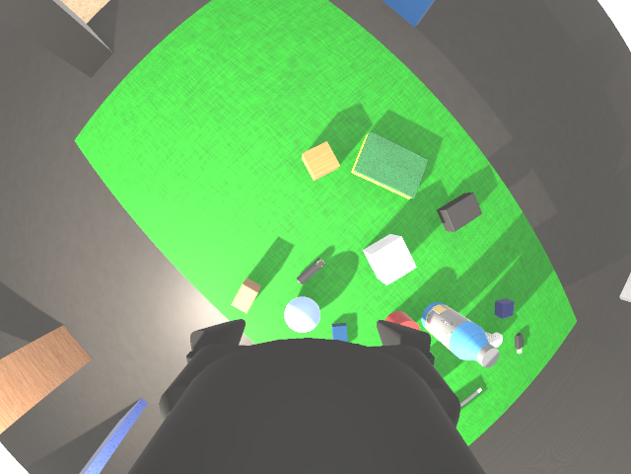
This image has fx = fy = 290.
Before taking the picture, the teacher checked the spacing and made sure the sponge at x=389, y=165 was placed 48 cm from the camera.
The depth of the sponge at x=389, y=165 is 48 cm.
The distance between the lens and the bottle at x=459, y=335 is 40 cm.
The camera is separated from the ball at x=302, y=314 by 45.7 cm.
